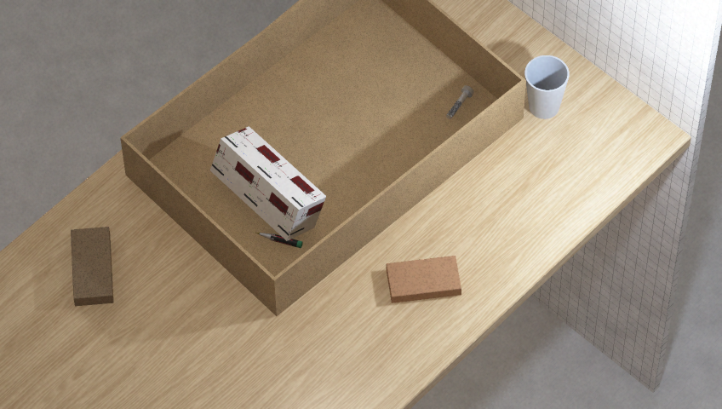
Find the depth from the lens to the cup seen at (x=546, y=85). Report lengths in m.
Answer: 5.06 metres
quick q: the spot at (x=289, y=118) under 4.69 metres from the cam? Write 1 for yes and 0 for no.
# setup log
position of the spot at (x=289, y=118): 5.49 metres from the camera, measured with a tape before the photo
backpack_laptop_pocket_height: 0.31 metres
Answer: 0
